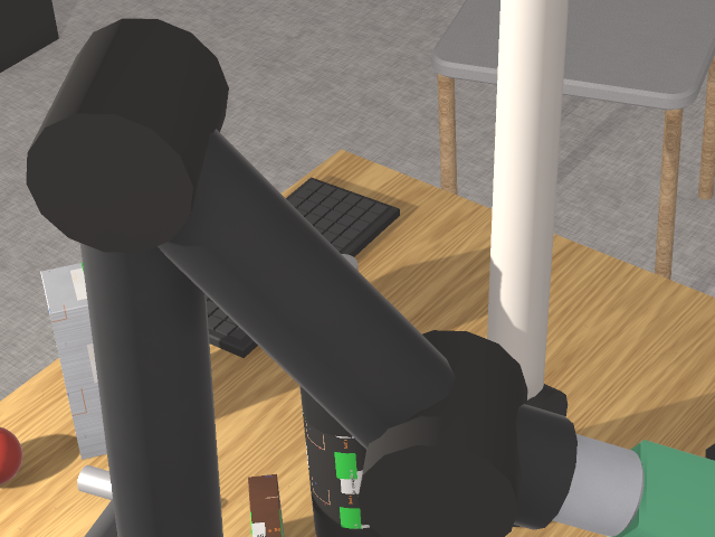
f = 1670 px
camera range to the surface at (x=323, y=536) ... 1.561 m
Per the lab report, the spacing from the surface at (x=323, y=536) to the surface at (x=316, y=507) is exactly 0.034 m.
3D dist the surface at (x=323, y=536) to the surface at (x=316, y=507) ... 0.034 m
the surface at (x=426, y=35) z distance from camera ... 3.76 m
